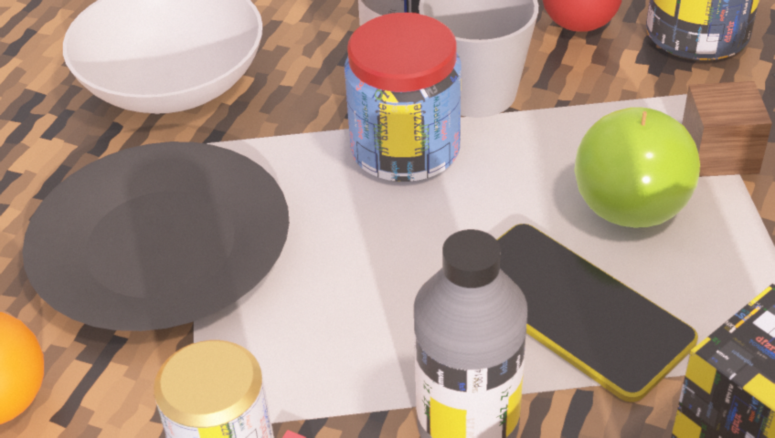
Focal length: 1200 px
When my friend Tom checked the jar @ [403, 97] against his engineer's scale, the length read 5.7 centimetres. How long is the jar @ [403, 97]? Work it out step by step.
True span ≈ 5.7 cm (from the question)
Answer: 5.7 cm
